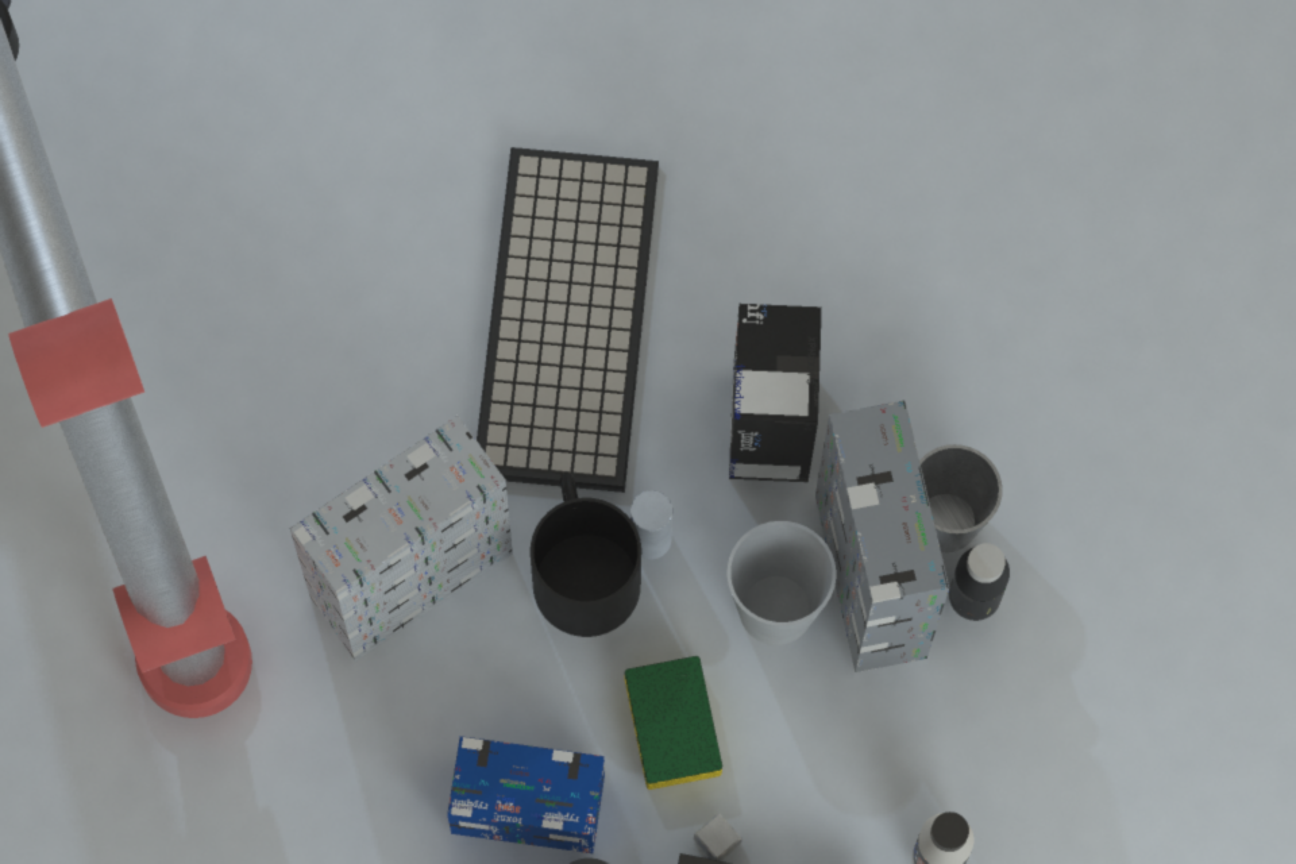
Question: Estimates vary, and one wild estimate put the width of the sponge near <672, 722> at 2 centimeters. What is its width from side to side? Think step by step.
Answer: Distance ≈ 305.2 cm
Edge pixels: (634, 730), (710, 715)
Apparent size = √((710 - 634)² + (730 - 715)²) = 77 px
Focal length ≈ 3700 px
Physical size = distance × apparent size / focal length = 305.2 × 77 / 3700 = 6.4 cm
